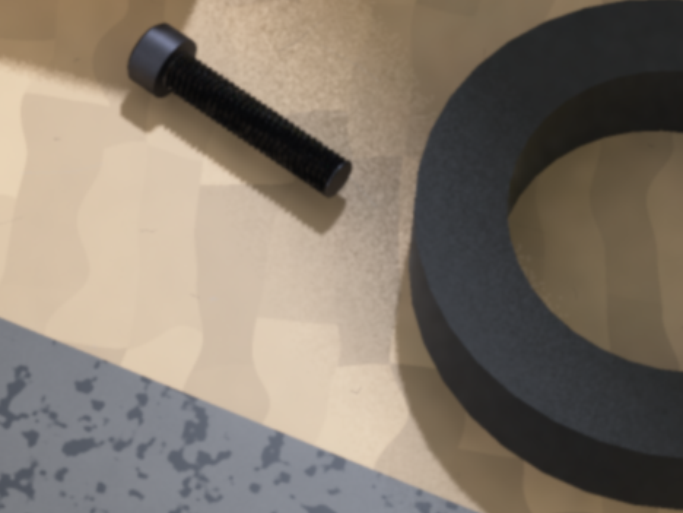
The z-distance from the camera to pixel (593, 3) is 24 inches.
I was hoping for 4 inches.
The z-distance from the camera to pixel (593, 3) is 24 inches.
